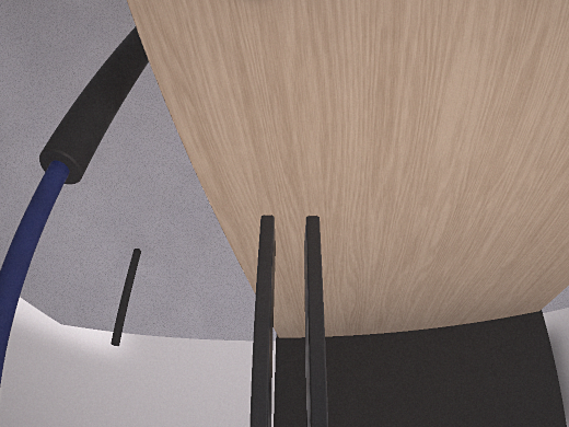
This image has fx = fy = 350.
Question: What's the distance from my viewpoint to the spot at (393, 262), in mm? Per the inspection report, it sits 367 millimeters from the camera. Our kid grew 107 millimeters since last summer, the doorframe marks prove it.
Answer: 367 millimeters

